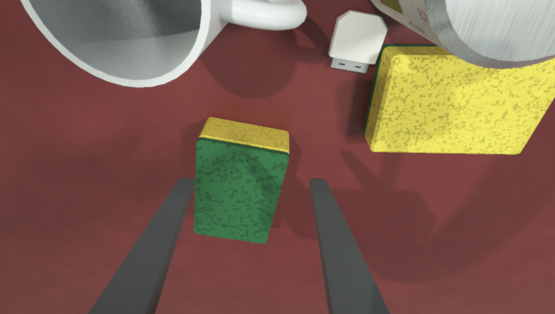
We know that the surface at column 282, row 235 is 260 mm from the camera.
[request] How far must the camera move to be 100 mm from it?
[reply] That comes to 160 mm.
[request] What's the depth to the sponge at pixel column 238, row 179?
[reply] It's 181 mm away.
